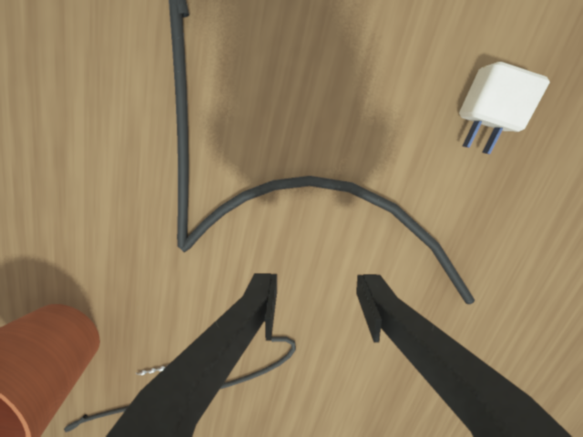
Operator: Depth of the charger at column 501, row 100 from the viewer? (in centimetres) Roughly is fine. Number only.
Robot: 15
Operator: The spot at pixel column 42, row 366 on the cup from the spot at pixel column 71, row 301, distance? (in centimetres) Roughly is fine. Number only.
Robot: 6
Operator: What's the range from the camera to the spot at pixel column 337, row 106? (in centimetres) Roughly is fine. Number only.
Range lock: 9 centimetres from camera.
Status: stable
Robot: 9
